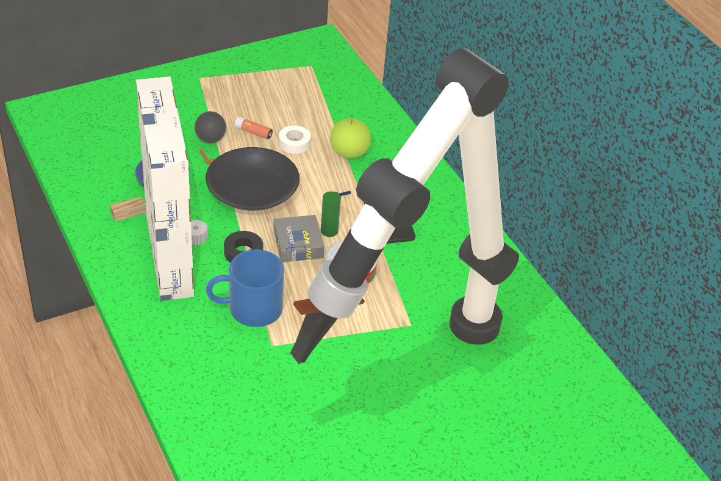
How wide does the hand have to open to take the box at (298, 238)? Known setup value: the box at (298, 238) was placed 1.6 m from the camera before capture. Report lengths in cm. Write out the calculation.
Distance from the camera = 160.0 cm (as stated)
Opposite edges: (275, 240), (320, 236)
Size in the image = sqrt((320 - 275)**2 + (240 - 236)**2) = 45 px
Focal length ~ 1200 px
Actual size = distance from the camera * size in the image / focal length = 160.0 * 45 / 1200 = 6.0 cm
